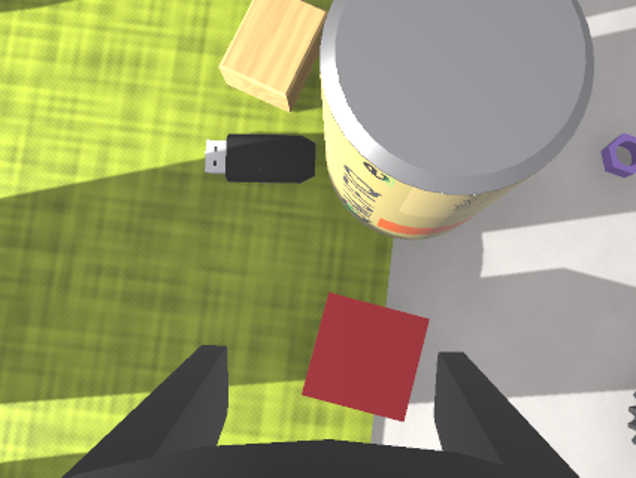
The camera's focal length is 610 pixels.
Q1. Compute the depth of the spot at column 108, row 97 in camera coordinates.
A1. Roughly 27.5 cm.

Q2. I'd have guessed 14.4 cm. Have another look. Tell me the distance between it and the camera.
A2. It's 27.5 cm away.

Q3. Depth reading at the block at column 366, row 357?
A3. The camera is 22.1 cm from the block at column 366, row 357.

